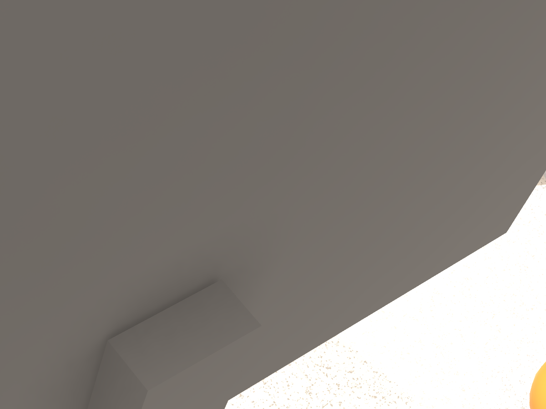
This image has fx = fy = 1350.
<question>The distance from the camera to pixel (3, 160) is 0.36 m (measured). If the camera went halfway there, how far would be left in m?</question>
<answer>0.18</answer>
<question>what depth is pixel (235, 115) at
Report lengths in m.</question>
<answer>0.432</answer>
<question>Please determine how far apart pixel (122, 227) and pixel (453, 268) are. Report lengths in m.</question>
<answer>0.528</answer>
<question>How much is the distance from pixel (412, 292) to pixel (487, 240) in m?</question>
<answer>0.166</answer>
